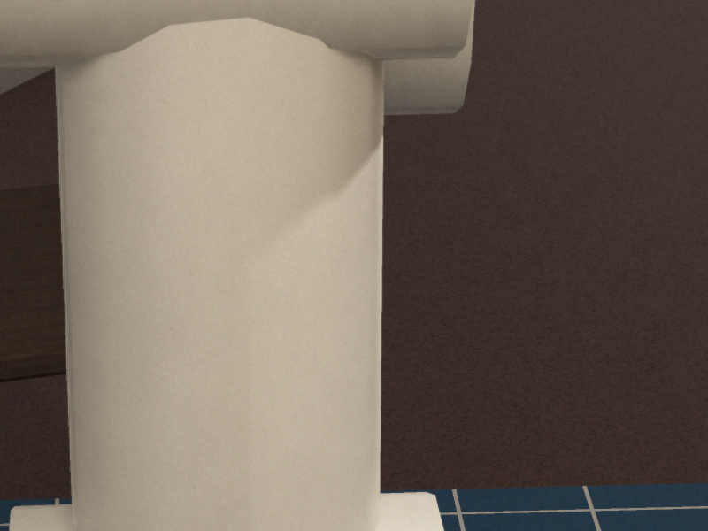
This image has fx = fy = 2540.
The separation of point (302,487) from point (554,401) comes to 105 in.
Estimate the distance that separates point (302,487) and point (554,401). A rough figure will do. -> It comes to 105 in.
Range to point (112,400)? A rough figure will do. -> The camera is 24 in from point (112,400).
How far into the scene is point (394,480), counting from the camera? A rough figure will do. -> The camera is 120 in from point (394,480).
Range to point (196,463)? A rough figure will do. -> Depth: 24 in.
